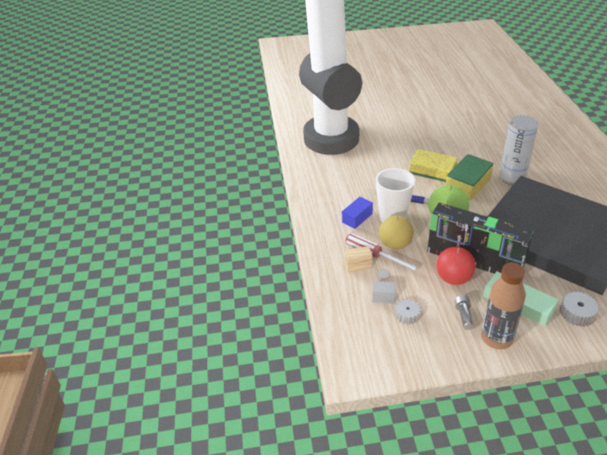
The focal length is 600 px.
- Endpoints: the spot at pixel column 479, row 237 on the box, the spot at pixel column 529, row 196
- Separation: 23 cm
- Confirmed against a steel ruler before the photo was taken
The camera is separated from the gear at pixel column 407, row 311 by 104.3 cm.
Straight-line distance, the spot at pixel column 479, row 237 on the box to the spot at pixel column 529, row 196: 23 cm.
